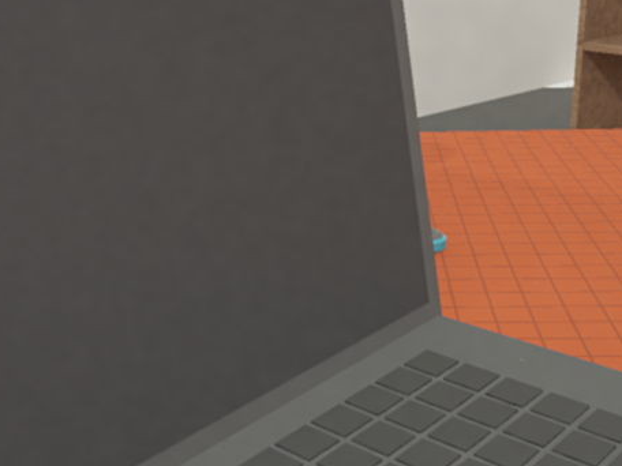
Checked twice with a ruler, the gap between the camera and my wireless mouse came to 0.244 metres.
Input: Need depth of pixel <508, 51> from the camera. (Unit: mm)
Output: Approximately 4513mm
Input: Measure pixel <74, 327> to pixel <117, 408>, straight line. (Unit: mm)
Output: Approximately 32mm
